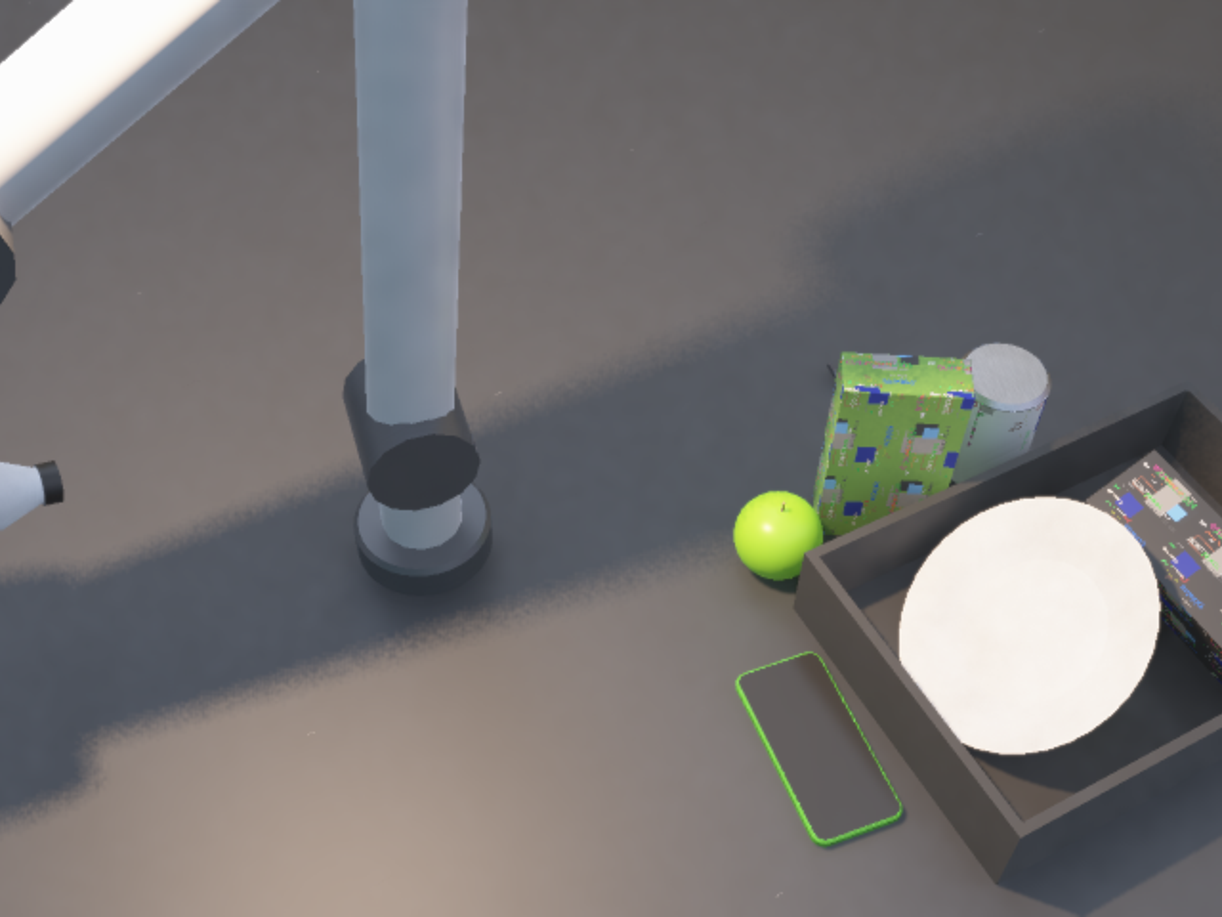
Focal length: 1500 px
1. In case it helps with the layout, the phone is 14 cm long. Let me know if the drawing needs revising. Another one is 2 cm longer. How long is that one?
It works out to 16 cm.
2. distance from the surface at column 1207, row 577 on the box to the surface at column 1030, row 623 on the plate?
Between the surface at column 1207, row 577 on the box and the surface at column 1030, row 623 on the plate, the distance is 12.5 cm.
